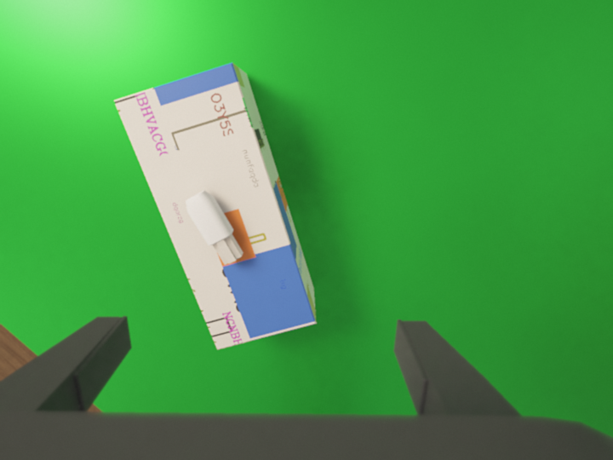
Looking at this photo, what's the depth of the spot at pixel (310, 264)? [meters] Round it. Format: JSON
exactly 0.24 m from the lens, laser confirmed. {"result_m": 0.24}
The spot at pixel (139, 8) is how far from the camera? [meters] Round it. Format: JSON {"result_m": 0.2}
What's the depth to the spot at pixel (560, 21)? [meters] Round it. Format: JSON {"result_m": 0.2}
